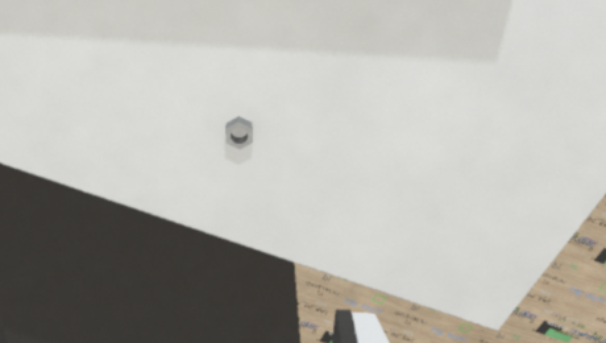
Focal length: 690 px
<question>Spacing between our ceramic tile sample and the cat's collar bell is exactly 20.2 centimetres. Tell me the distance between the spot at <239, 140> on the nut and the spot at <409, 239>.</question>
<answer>10.7 centimetres</answer>
